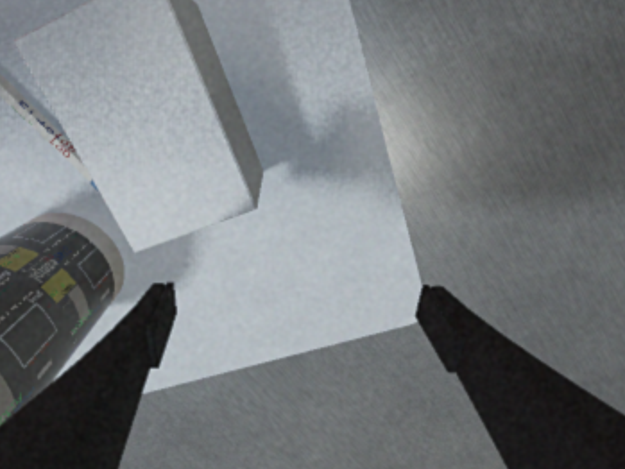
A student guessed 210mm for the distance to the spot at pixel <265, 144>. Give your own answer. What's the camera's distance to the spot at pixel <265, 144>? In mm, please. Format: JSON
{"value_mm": 184}

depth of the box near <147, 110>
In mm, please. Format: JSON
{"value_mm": 115}

